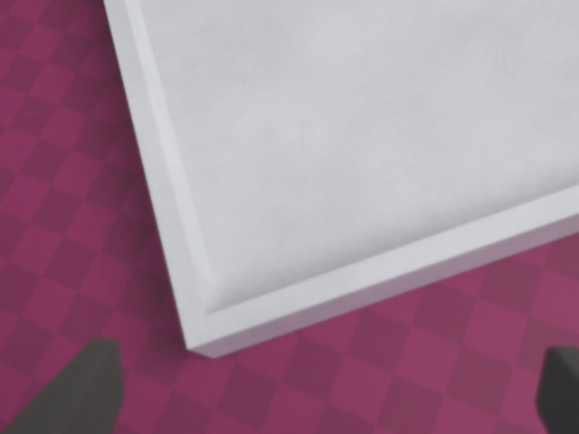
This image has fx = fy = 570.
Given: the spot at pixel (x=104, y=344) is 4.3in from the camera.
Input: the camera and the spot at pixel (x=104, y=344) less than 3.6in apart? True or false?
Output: false
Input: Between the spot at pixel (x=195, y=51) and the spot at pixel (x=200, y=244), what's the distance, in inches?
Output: 3.6in
